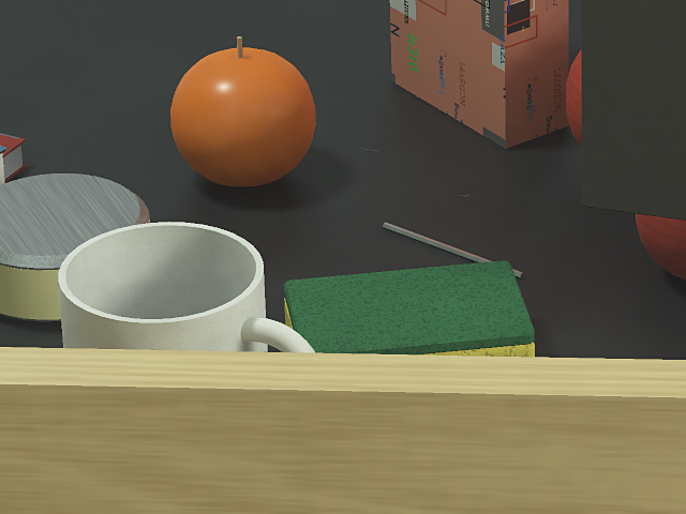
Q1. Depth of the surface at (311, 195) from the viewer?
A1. 1800 mm.

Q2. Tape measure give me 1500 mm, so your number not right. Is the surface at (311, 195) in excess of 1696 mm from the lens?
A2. No.

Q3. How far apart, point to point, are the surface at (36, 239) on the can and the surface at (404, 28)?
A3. 219 mm.

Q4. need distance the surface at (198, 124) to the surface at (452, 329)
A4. 171 mm.

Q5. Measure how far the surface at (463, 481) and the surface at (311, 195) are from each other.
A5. 620 mm.

